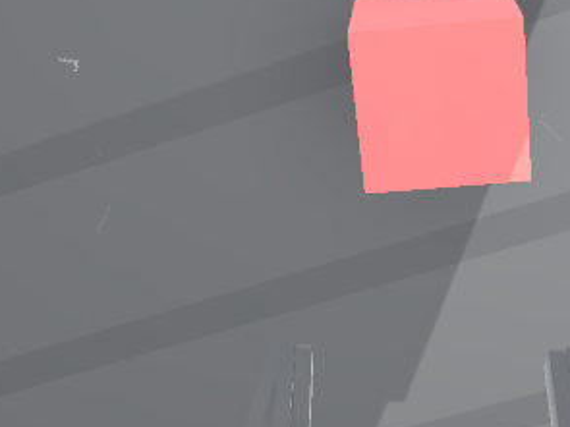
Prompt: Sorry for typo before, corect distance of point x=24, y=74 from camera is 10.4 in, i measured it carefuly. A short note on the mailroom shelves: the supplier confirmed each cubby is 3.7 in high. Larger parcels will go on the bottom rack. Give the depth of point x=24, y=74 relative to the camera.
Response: The depth of point x=24, y=74 is 10.4 in.

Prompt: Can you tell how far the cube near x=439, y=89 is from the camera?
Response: The cube near x=439, y=89 has a depth from the camera of 8.4 in.

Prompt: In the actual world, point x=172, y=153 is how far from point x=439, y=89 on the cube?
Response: Measured in 3D, the distance from point x=439, y=89 on the cube to point x=172, y=153 is 3.4 in.

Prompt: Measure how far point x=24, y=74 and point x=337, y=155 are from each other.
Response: Between point x=24, y=74 and point x=337, y=155, the distance is 3.4 in.

